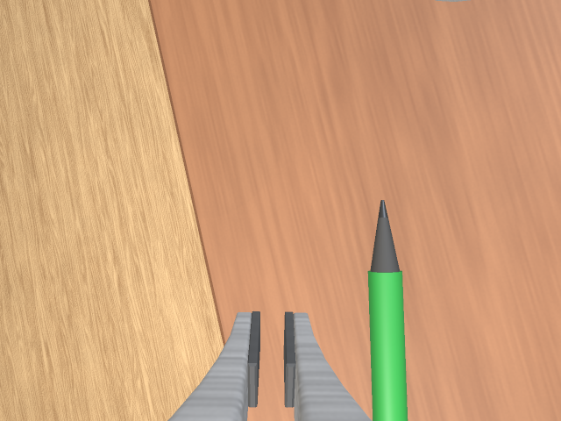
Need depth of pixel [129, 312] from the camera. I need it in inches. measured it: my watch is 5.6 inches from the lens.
~36.1 inches

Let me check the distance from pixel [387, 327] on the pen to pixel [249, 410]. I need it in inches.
~2.4 inches

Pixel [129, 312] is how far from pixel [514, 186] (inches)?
~35.3 inches

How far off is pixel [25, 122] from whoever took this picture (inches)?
~39.8 inches

